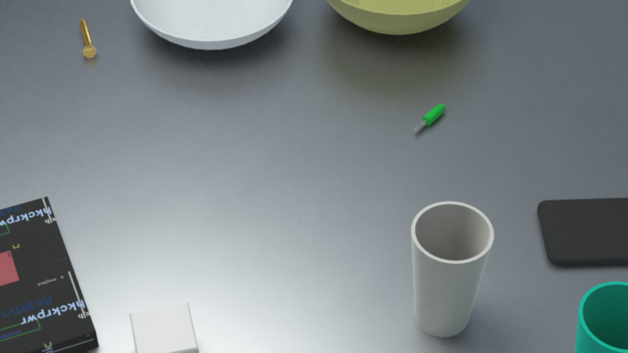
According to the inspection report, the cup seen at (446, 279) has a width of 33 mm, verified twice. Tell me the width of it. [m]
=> 0.033
